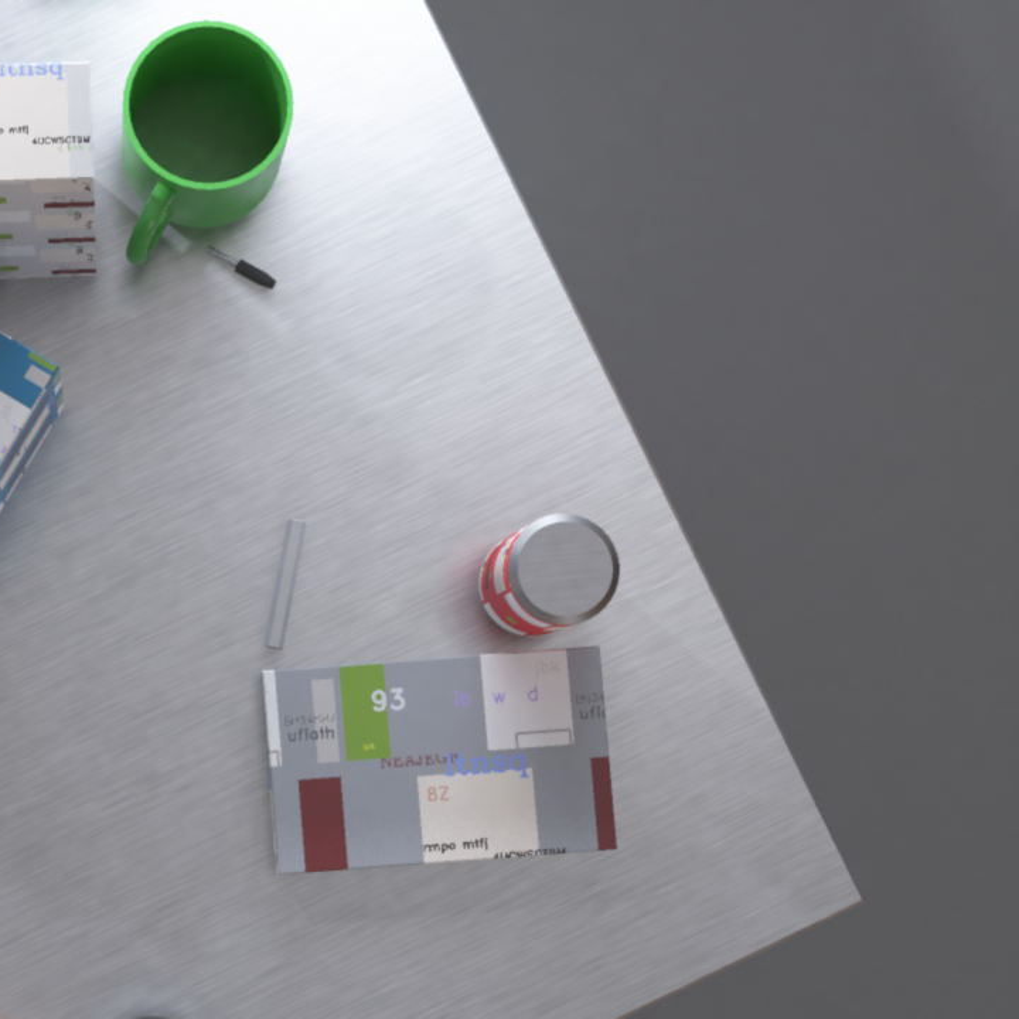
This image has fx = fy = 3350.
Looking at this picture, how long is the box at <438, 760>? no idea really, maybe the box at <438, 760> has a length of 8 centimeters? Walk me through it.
Depth ≈ 168.6 cm
Edges: (269, 773), (608, 747)
Span in pixels = √((608 - 269)² + (773 - 747)²) = 340 px
Real span = depth · span in pixels / focal length = 168.6 · 340 / 3350 = 17.1 cm
